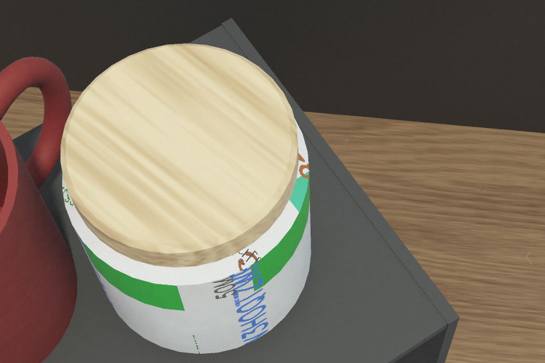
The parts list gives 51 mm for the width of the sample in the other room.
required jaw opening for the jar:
78 mm
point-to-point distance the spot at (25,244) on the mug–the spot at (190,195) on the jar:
60 mm
